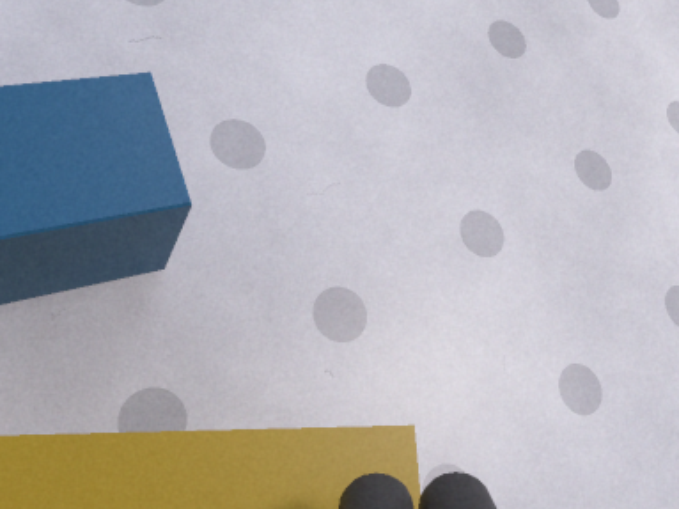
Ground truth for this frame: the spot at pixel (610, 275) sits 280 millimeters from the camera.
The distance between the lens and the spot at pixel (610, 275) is 280 millimeters.
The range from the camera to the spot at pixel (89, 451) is 141 millimeters.
